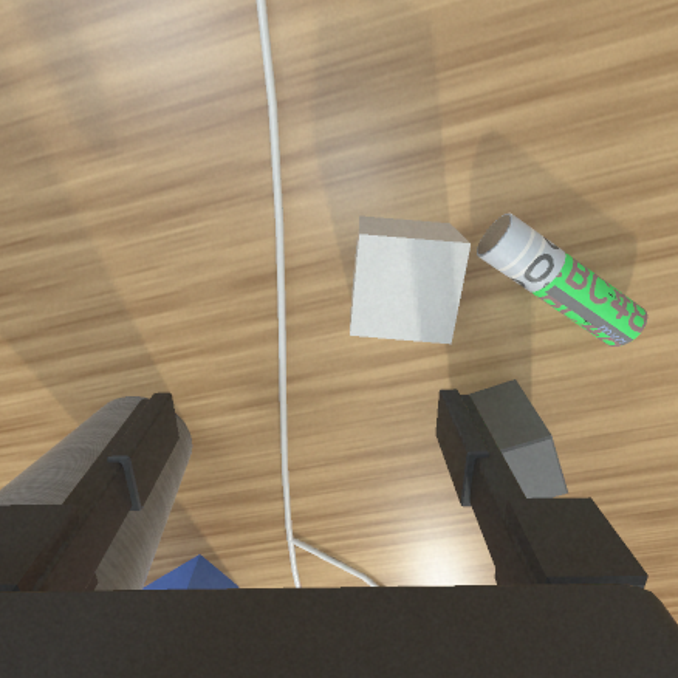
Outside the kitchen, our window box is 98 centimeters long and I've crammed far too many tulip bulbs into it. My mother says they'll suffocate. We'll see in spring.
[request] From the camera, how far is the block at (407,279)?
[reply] The depth is 14.2 centimeters.
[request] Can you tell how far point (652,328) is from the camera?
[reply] About 18.3 centimeters.
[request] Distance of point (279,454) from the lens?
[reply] Point (279,454) sits about 21.7 centimeters away.
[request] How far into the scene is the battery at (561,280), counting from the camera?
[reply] I'd say 15.7 centimeters.
